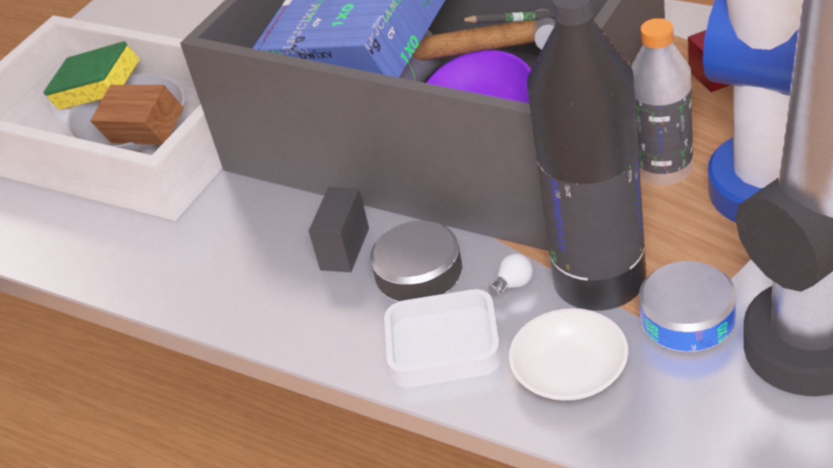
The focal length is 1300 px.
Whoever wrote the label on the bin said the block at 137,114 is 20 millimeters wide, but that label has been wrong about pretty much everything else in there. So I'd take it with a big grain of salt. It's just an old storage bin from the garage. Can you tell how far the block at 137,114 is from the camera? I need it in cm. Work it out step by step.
Real span ~ 6.3 cm
Endpoints: (136, 144), (138, 85)
Span in pixels = sqrt((138 - 136)**2 + (144 - 85)**2) = 59 px
Depth = focal length * real span / span in pixels = 1300 * 6.3 / 59 = 138.8 cm
